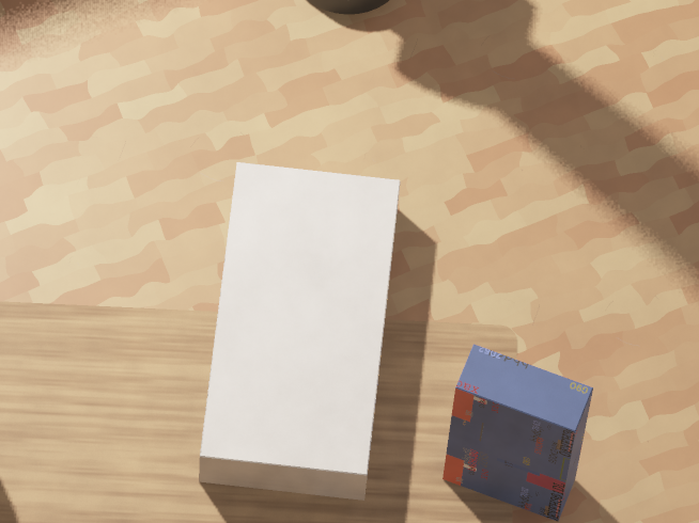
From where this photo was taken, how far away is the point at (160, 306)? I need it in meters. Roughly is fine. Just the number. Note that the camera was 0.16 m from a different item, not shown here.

4.3

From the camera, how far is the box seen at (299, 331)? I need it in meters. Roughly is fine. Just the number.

4.2

